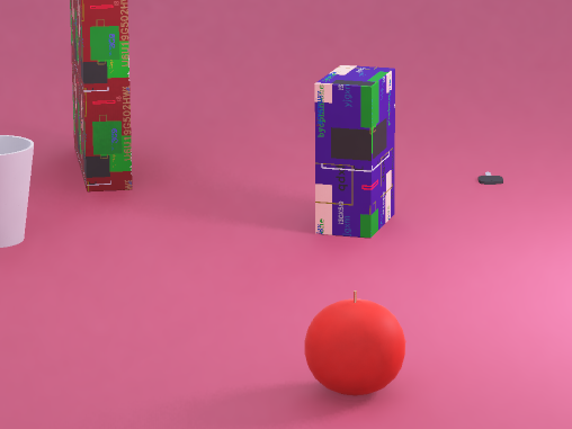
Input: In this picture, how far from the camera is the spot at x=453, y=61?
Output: Close to 10.8 feet.
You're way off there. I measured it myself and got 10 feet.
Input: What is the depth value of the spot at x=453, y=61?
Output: That's 10 feet.
